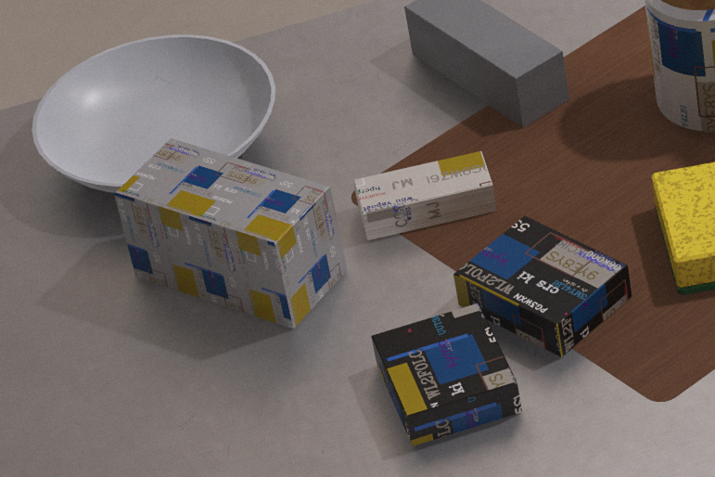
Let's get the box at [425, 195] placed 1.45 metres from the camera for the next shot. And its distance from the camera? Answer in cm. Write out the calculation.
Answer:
Actual size ≈ 4.3 cm
Endpoints: (418, 165), (432, 224)
Size in pixels = √((432 − 418)² + (224 − 165)²) = 61 px
Focal length ≈ 3120 px
Depth = focal length × actual size / size in pixels = 3120 × 4.3 / 61 = 219.9 cm
